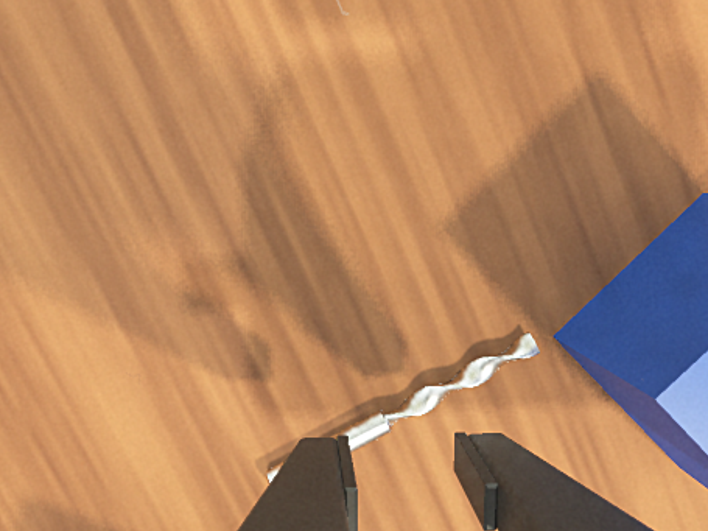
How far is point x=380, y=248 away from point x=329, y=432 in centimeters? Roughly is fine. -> 4 centimetres
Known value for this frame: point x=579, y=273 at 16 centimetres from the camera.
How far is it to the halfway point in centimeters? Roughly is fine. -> 8 centimetres
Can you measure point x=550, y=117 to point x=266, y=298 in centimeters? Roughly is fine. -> 7 centimetres
